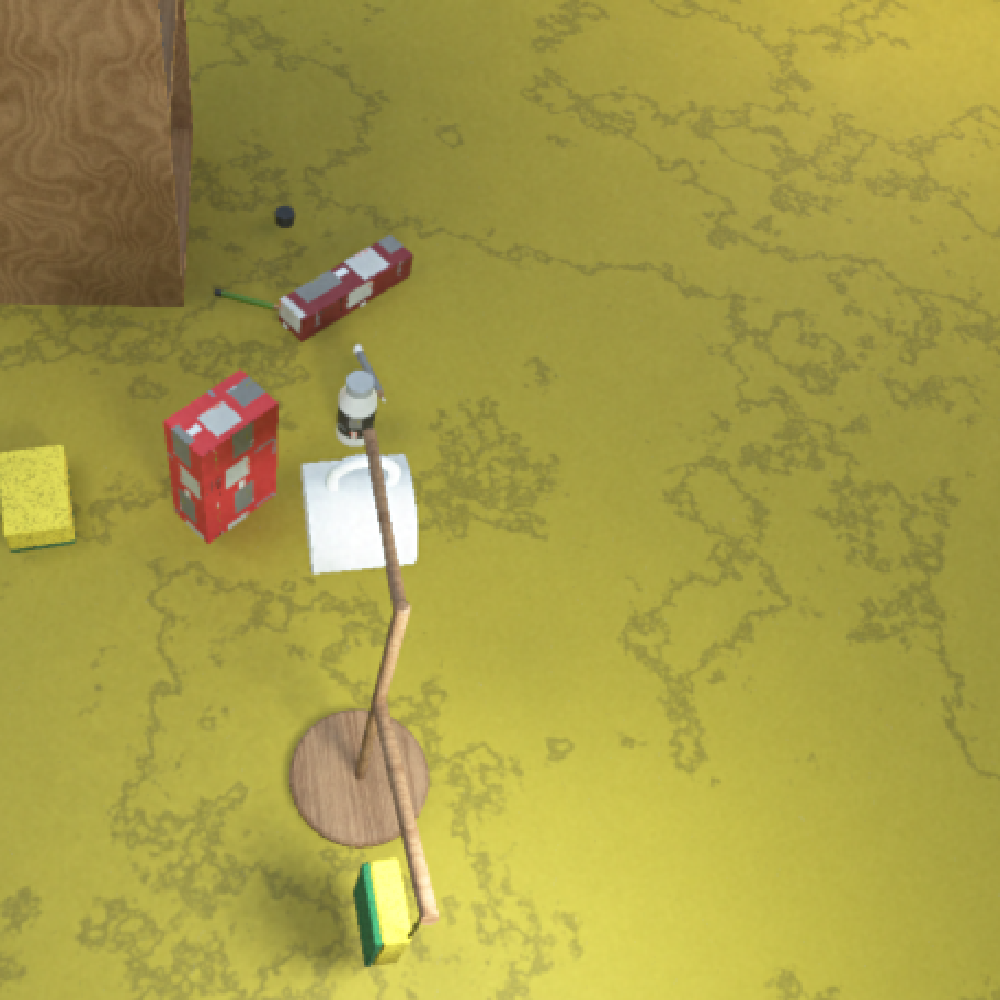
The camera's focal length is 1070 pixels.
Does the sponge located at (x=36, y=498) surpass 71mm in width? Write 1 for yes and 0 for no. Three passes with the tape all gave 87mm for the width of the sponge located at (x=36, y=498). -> 1.
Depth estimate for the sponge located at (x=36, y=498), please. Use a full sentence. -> The distance from the camera to the sponge located at (x=36, y=498) is 1403mm.
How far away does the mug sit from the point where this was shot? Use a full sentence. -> The camera is separated from the mug by 1050mm.
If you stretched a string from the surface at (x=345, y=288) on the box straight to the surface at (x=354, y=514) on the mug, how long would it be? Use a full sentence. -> A straight line from the surface at (x=345, y=288) on the box to the surface at (x=354, y=514) on the mug would be 682mm long.
